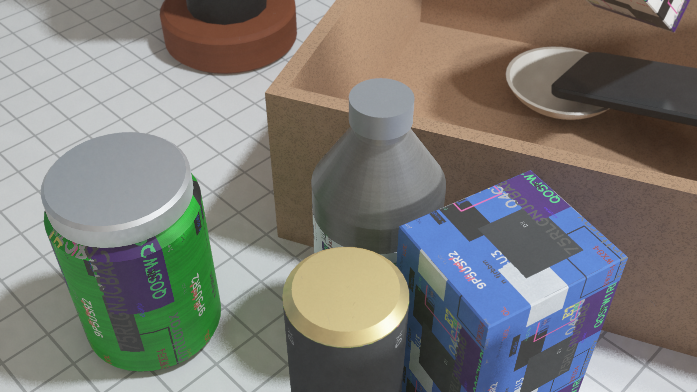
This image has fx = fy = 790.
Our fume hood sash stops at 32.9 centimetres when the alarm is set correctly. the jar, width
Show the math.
Depth ≈ 41.1 cm
Endpoints: (64, 278), (206, 223)
Span in pixels = √((206 - 64)² + (278 - 223)²) = 152 px
True span = depth · span in pixels / focal length = 41.1 · 152 / 790 = 7.9 cm
